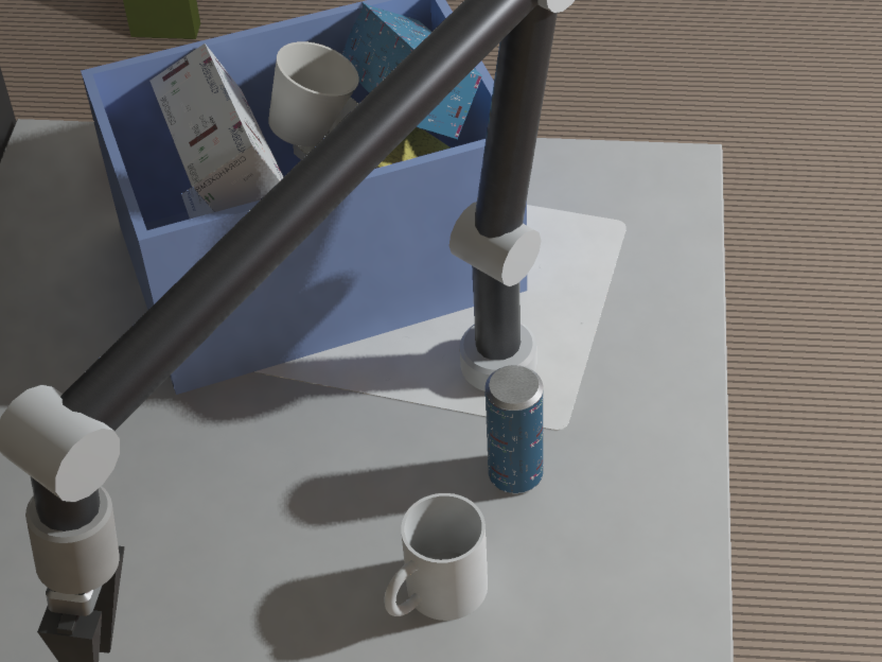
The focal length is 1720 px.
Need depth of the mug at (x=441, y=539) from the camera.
5.2 feet
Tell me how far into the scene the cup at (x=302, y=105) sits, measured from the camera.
5.6 feet
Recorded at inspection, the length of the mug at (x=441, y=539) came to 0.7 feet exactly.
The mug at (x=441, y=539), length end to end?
0.7 feet
